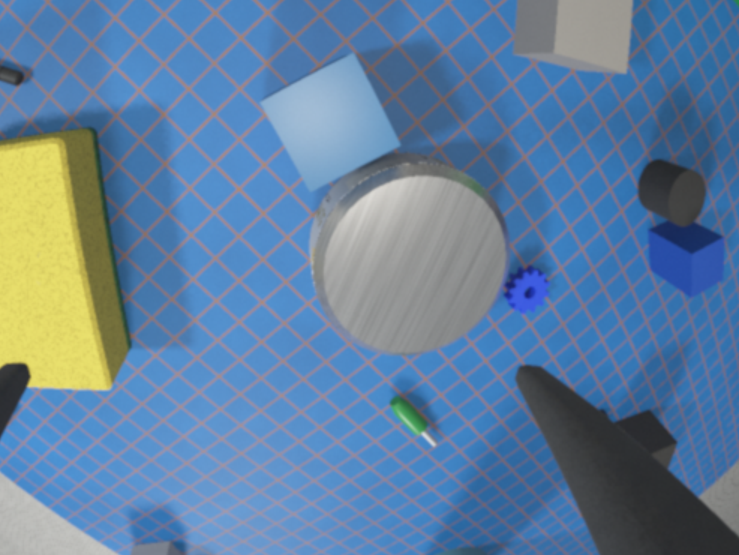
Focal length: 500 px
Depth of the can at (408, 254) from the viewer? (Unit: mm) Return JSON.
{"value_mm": 196}
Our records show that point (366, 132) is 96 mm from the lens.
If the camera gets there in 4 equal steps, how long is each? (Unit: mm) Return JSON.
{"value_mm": 24}
